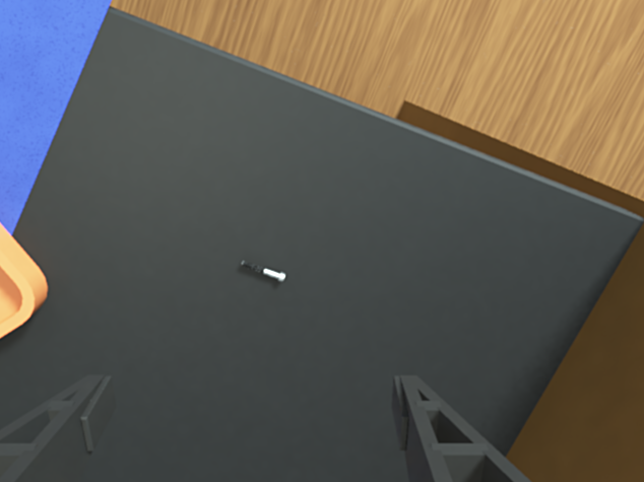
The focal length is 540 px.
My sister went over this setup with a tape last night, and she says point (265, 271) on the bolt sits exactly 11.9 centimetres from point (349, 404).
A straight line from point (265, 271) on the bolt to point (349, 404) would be 11.9 centimetres long.
